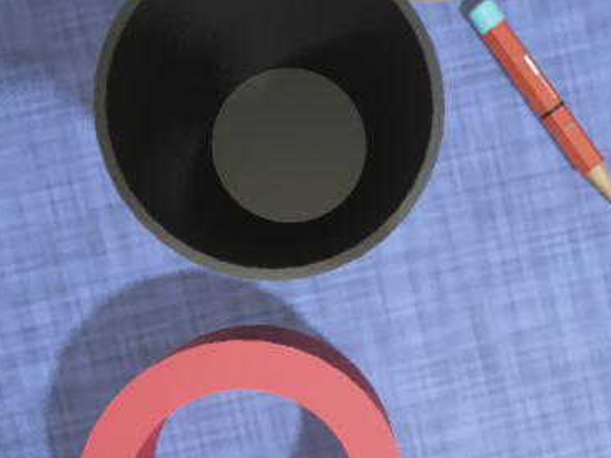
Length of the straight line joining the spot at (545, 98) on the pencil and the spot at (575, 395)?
~11.4 centimeters.

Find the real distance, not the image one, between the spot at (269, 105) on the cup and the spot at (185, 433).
~12.7 centimeters.

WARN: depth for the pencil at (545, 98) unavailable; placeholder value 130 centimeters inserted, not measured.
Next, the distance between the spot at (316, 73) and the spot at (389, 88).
~6 centimeters.

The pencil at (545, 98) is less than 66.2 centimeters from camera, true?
Yes.

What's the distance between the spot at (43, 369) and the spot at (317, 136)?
~13.4 centimeters.

